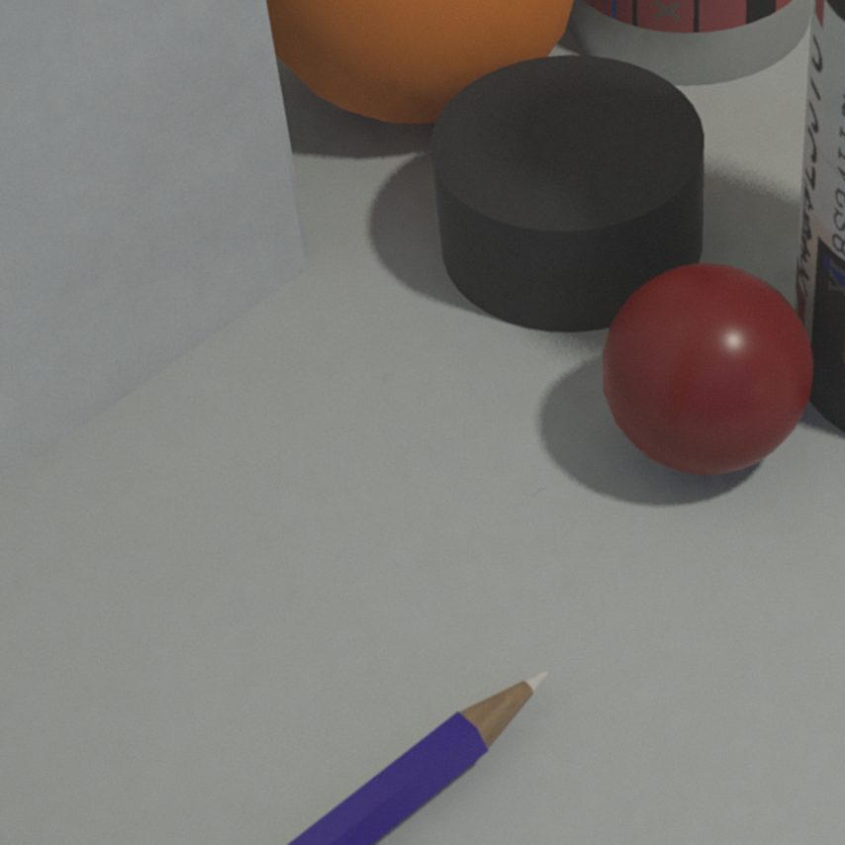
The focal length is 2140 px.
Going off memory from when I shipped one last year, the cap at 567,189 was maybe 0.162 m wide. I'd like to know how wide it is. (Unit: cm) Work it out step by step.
Depth ≈ 43.3 cm
Edge pixels: (435, 193), (703, 193)
Size in pixels = 703 − 435 = 268 px
True size = depth × size in pixels ÷ focal length = 43.3 × 268 ÷ 2140 = 5.4 cm
